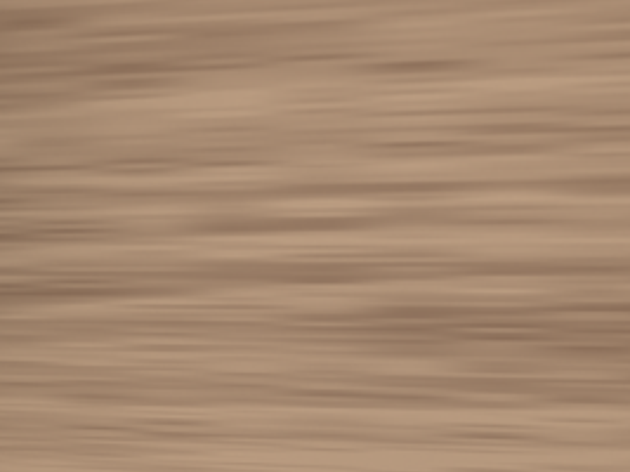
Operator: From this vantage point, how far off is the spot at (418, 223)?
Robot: About 12.9 centimetres.
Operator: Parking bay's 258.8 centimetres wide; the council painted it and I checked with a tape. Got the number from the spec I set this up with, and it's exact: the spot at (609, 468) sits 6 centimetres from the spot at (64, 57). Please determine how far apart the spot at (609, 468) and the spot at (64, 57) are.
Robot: It comes to 6 centimetres.
